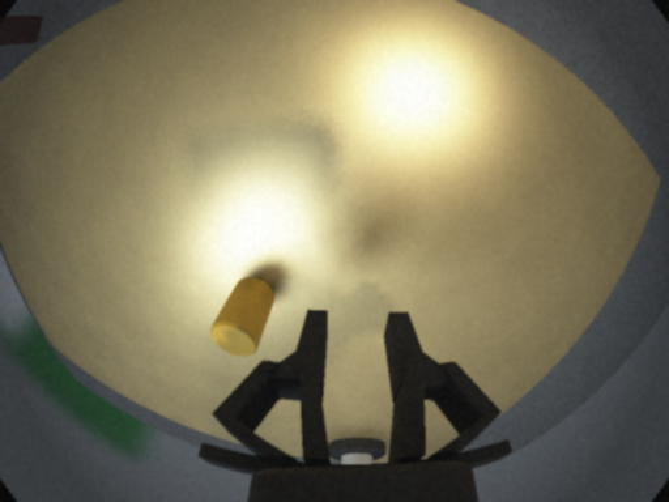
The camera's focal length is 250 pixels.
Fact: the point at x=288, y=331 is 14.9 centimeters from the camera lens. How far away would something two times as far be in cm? 29.8 centimeters.
